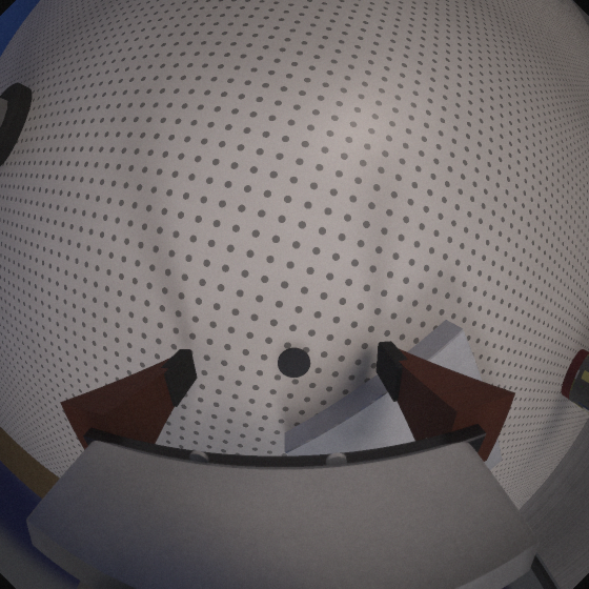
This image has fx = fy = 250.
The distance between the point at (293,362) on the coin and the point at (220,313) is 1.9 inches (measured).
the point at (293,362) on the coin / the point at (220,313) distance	1.9 inches
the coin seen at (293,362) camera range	5.4 inches
